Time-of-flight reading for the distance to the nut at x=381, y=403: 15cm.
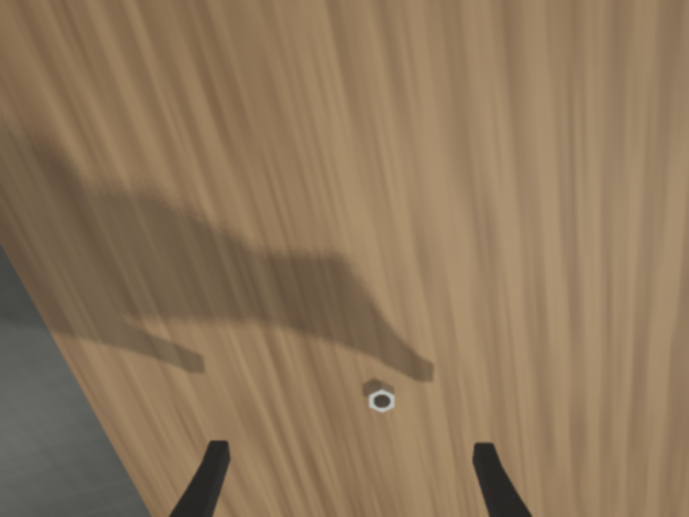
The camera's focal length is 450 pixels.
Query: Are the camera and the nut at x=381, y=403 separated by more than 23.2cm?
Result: Nope
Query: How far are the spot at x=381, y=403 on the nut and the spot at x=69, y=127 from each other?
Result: 12.3cm
